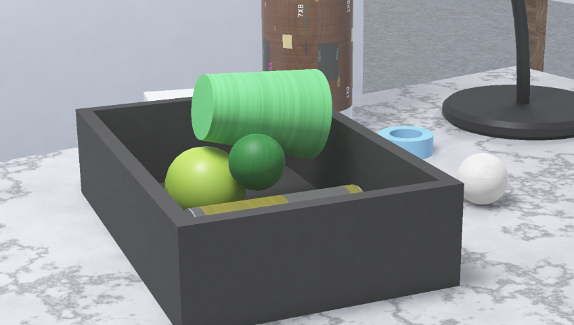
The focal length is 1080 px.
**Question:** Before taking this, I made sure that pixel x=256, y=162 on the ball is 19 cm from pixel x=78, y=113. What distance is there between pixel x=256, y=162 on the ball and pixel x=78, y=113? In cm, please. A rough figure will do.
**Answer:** 19 cm

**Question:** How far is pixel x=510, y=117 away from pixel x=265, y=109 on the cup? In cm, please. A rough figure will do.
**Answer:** 36 cm

